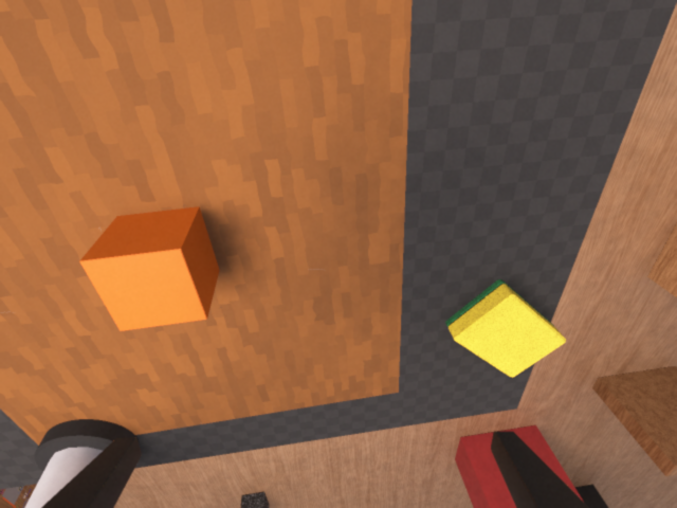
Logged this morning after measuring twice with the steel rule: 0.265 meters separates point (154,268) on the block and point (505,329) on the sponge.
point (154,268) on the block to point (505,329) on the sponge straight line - 0.265 meters
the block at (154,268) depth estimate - 0.188 meters
